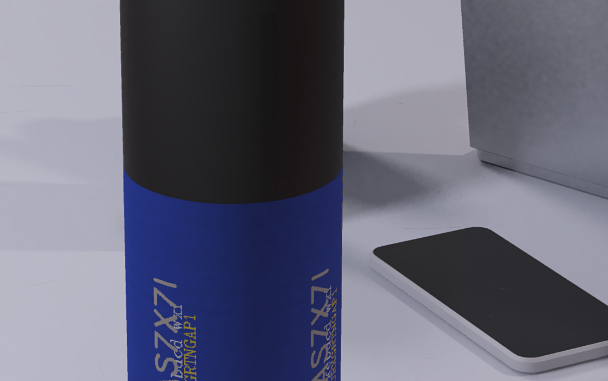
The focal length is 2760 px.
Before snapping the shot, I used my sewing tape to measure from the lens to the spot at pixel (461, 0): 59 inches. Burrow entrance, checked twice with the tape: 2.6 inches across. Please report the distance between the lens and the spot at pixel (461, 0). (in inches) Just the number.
59
